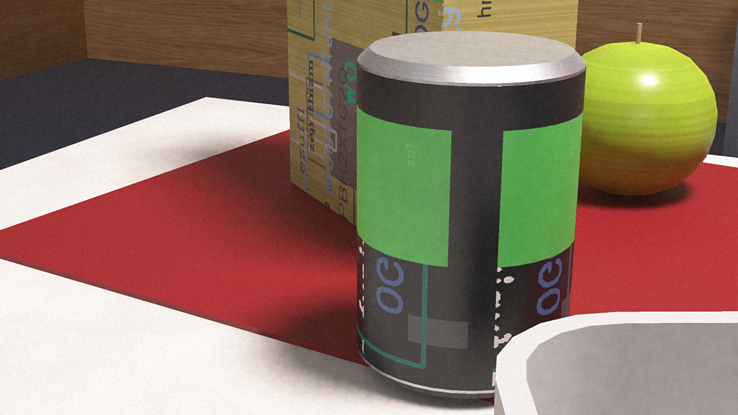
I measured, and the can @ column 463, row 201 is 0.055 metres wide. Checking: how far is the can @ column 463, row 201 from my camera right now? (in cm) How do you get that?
Actual size = 5.5 cm (from the question)
Endpoints: (357, 214), (575, 214)
Size in pixels = 575 − 357 = 218 px
Focal length ≈ 1080 px
Depth = focal length × actual size / size in pixels = 1080 × 5.5 / 218 = 27.2 cm
